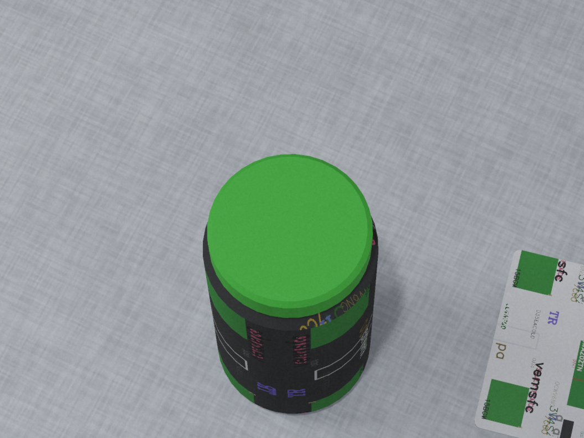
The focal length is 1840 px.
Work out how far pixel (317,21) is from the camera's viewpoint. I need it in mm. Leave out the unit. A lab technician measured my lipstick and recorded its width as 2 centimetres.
882
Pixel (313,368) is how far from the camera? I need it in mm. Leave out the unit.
745
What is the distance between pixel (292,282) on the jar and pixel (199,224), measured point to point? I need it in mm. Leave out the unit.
168
